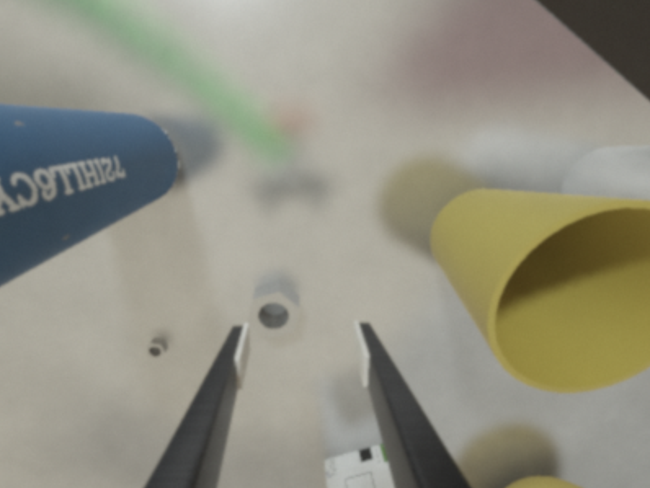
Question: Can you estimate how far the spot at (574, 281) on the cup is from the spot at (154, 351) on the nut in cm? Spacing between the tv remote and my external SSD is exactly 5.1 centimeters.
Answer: 27.3 cm

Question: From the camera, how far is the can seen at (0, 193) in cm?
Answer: 6.7 cm

